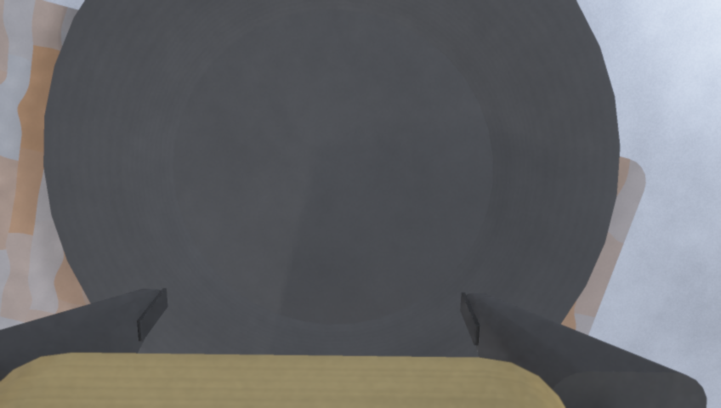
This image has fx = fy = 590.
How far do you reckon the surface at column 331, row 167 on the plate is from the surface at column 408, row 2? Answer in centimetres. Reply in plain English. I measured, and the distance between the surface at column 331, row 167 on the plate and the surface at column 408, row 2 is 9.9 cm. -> Straight-line distance, the surface at column 331, row 167 on the plate to the surface at column 408, row 2: 9.9cm.
